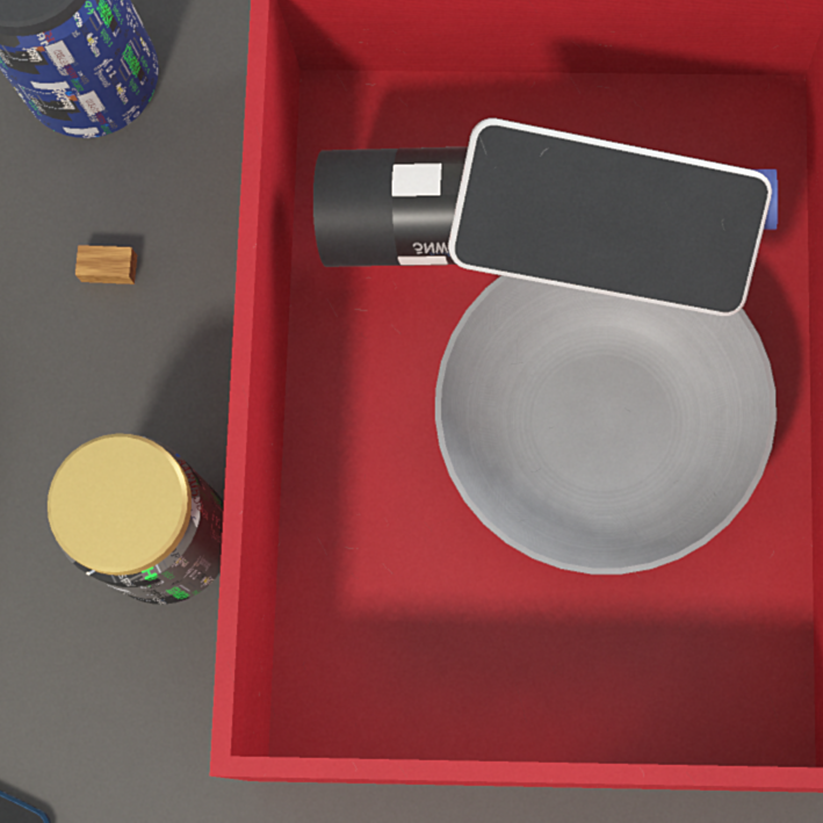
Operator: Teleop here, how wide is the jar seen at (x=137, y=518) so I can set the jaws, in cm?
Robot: 7.1 cm.
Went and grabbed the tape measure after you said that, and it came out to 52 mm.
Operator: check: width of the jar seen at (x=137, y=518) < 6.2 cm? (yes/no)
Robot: Yes.
